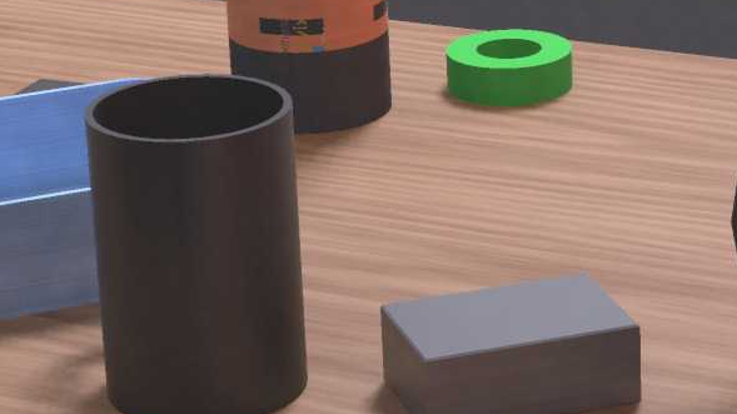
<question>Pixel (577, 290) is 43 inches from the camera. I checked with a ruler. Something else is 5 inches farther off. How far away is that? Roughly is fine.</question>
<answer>48 inches</answer>
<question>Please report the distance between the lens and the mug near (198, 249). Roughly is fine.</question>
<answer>41 inches</answer>
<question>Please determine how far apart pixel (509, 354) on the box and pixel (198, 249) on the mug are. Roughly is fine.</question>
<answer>5 inches</answer>
